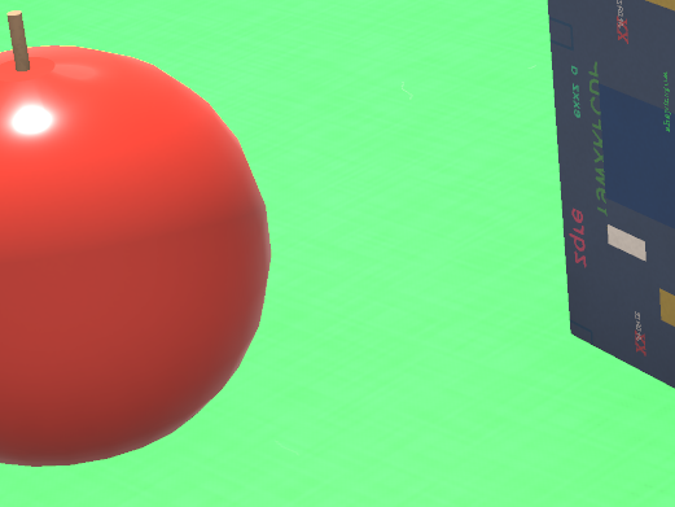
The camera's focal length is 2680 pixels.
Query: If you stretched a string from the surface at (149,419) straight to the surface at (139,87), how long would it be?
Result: 5.6 centimeters
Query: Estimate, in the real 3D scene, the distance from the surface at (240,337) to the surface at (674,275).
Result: 7.5 centimeters
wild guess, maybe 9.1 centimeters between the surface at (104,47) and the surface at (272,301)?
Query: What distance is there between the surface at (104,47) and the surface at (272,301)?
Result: 15.3 centimeters
